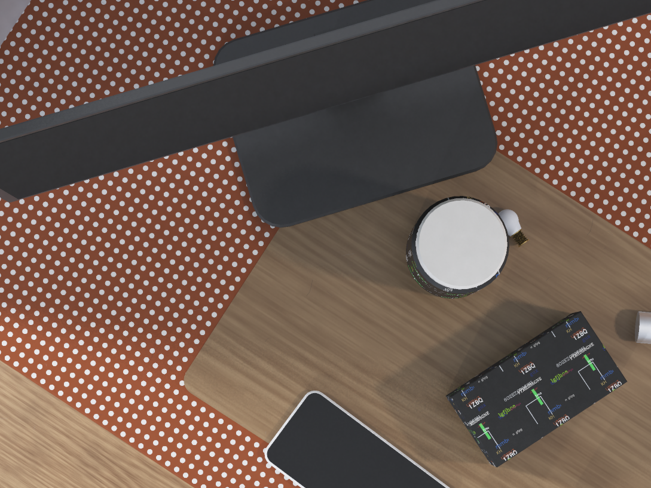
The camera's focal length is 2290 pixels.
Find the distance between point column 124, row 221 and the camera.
199 cm
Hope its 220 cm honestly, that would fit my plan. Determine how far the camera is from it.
199 cm
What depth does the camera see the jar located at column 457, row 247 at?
184 cm
